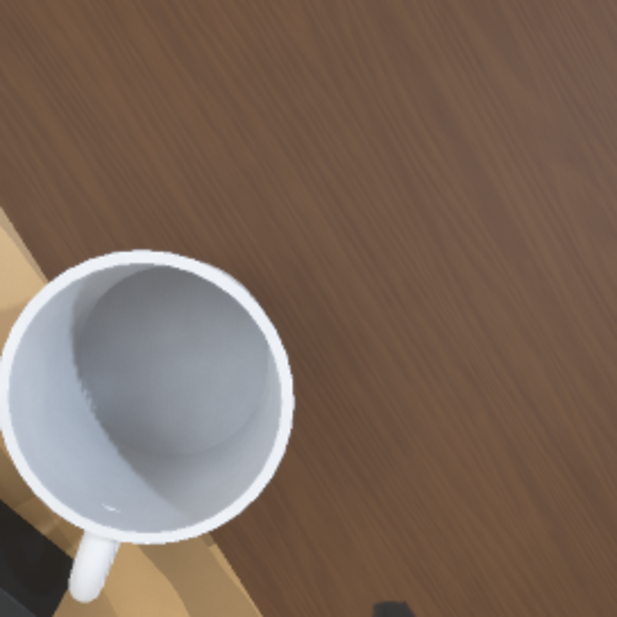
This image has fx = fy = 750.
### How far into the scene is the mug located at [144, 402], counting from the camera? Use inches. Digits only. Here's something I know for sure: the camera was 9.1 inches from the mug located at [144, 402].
9.1

